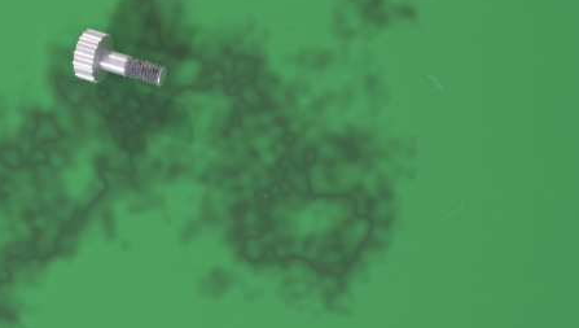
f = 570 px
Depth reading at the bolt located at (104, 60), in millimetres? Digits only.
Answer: 224
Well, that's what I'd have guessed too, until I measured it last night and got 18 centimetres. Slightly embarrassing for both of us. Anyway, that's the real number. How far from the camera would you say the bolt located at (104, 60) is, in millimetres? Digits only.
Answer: 180
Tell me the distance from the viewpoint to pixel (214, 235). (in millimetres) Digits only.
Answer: 193
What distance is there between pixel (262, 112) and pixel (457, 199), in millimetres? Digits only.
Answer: 71
